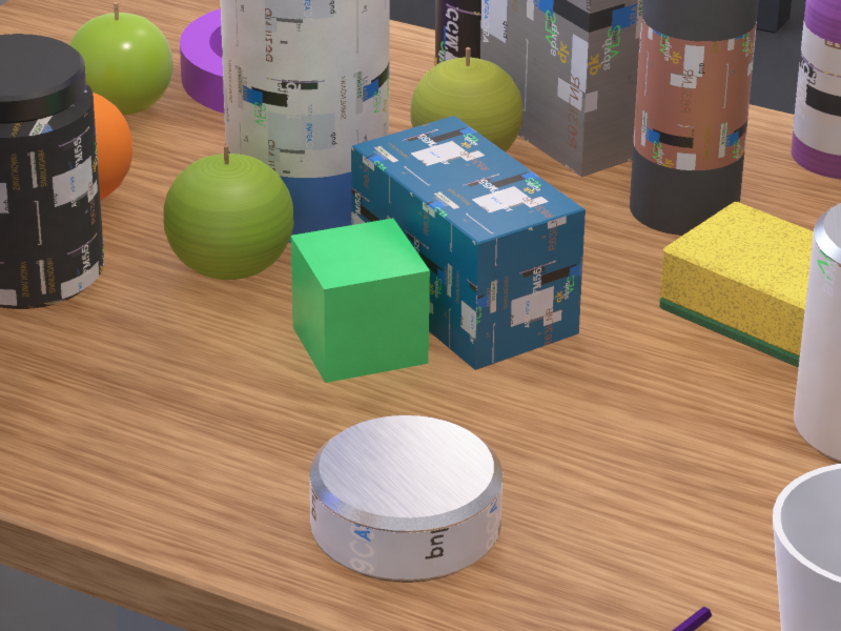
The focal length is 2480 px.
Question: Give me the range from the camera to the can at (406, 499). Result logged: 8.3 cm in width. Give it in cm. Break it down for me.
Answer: True size: about 8.3 cm (your figure)
Endpoints: (310, 499), (501, 499)
Size in the image = 501 - 310 = 191 px
Depth = focal length * true size / size in the image = 2480 * 8.3 / 191 = 107.8 cm
